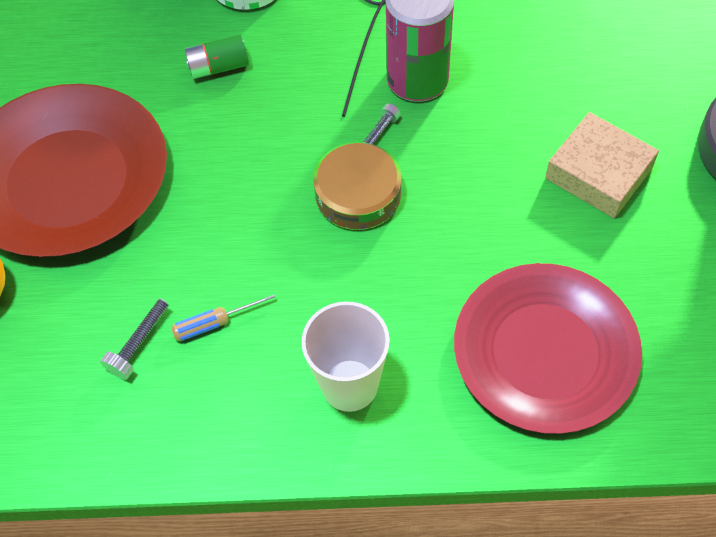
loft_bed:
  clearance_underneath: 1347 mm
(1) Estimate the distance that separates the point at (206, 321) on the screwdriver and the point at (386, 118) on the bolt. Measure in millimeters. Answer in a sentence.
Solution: The 3D distance between the point at (206, 321) on the screwdriver and the point at (386, 118) on the bolt comes to 285 mm.
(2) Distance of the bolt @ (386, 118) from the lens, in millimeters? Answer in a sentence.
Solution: The distance between the lens and the bolt @ (386, 118) is 1055 mm.
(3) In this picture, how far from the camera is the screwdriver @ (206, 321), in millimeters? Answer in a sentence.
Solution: The screwdriver @ (206, 321) has a depth from the camera of 942 mm.
